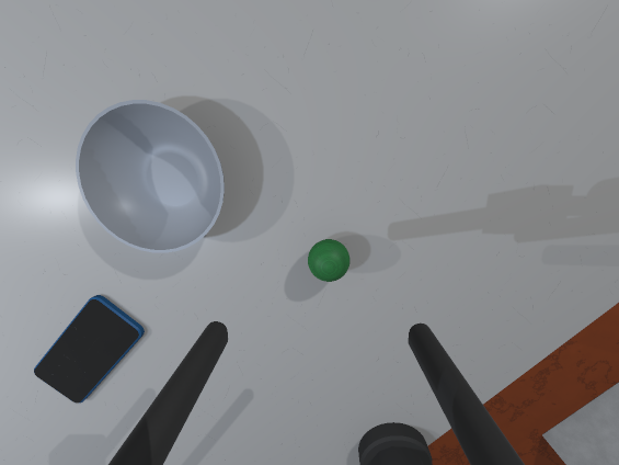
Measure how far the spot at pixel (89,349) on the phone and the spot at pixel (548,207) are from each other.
0.539 m.
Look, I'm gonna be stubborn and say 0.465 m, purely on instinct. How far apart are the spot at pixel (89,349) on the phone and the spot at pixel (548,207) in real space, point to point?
0.539 m.
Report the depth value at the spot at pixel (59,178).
0.282 m.
